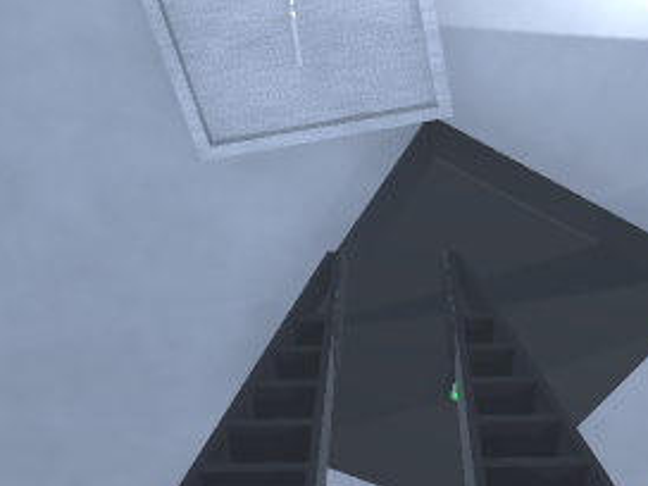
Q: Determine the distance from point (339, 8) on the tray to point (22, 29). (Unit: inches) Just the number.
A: 6.4
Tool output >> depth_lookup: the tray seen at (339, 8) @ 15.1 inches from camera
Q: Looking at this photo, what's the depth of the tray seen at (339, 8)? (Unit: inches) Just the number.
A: 15.1
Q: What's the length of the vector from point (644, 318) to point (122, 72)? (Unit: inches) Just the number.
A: 12.5
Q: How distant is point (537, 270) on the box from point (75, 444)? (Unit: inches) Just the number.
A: 14.3
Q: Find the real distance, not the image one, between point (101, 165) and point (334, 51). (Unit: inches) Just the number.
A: 5.9
